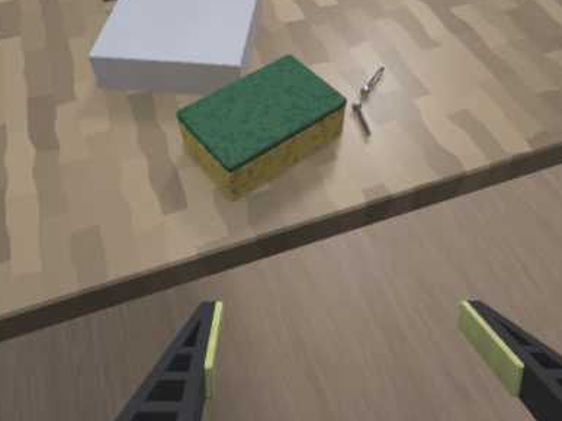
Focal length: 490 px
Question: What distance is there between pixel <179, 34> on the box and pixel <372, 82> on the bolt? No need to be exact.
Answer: 6 in

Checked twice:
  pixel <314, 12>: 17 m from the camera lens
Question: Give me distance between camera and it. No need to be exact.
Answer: About 17 in, going by the photo. Is 17 m a typo?

